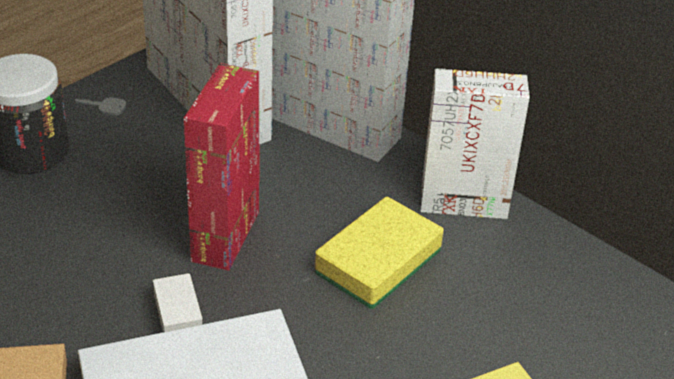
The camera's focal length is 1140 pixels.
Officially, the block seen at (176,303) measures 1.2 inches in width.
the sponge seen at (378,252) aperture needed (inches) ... 2.6
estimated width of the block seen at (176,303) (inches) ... 1.2
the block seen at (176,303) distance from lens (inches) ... 35.3
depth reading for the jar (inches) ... 39.3
